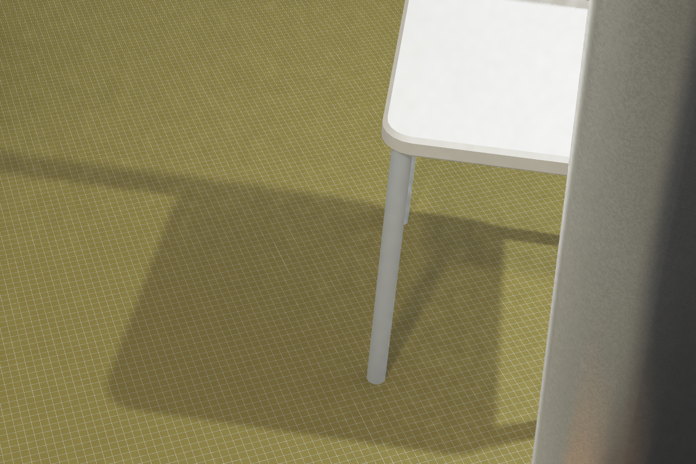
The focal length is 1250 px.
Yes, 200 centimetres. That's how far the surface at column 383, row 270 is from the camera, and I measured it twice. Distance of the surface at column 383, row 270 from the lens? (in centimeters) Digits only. 200
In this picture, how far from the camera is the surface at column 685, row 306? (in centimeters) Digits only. 36.6
